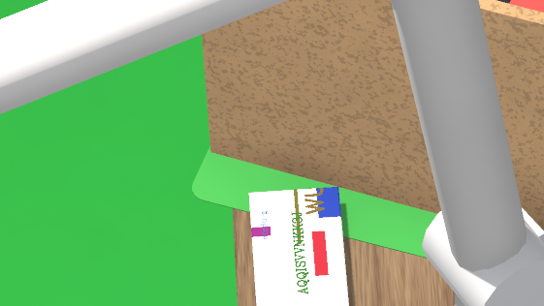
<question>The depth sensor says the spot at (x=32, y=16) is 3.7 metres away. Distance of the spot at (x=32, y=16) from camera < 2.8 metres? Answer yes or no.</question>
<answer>no</answer>
